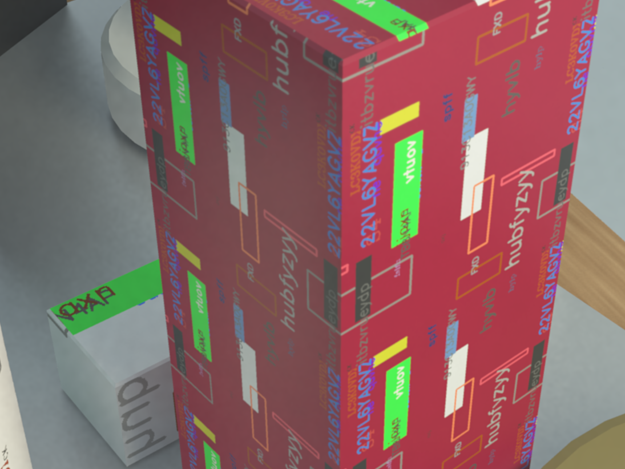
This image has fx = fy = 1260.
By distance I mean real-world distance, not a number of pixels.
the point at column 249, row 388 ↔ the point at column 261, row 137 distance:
79 millimeters
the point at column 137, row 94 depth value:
517 millimeters
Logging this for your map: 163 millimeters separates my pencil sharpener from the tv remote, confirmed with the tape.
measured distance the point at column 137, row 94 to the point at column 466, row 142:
283 millimeters
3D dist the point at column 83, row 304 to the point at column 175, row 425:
49 millimeters
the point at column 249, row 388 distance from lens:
307 millimeters
